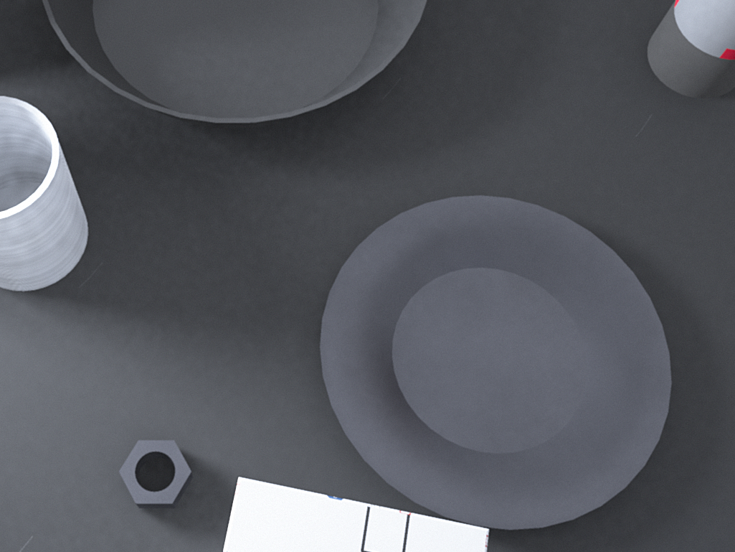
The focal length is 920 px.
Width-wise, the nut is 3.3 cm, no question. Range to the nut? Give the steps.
Real size = 3.3 cm, as given
Edges: (128, 489), (183, 459)
Apparent size = sqrt((183 - 128)^2 + (489 - 459)^2) = 63 px
Depth = focal length * real size / apparent size = 920 * 3.3 / 63 = 48.2 cm
